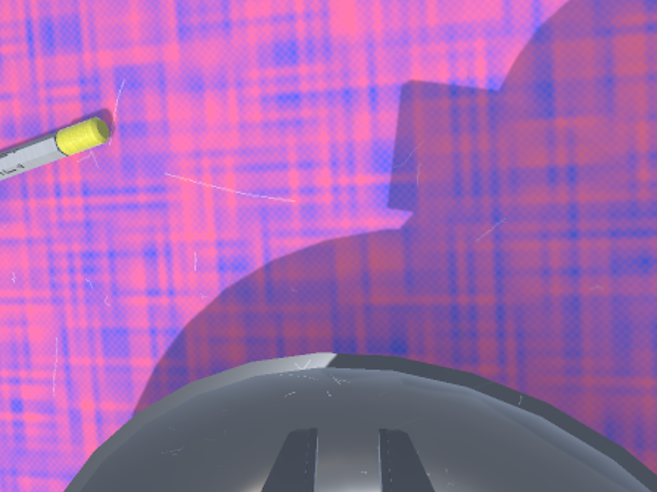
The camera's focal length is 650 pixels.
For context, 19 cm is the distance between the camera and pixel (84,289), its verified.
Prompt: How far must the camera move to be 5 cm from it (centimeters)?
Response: It works out to 14 cm.

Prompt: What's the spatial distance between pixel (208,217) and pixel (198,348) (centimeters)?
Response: It comes to 3.7 cm.

